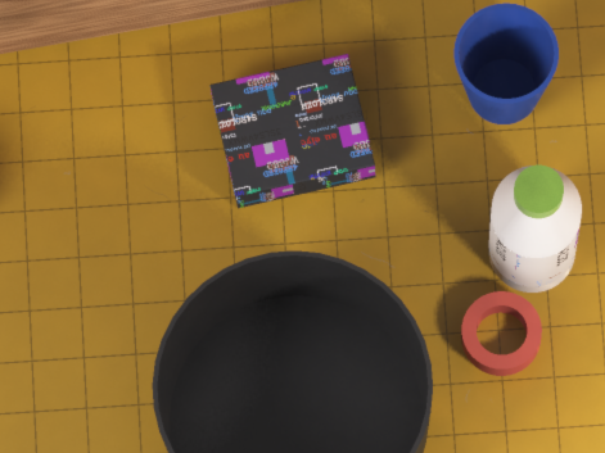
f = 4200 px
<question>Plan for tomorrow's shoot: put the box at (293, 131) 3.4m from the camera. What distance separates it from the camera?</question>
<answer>About 2.6m from the camera.</answer>
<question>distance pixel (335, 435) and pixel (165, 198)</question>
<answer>About 0.2m.</answer>
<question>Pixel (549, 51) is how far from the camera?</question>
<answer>Roughly 2.6m from the viewpoint.</answer>
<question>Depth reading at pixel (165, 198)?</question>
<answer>It's roughly 2.7m from the lens.</answer>
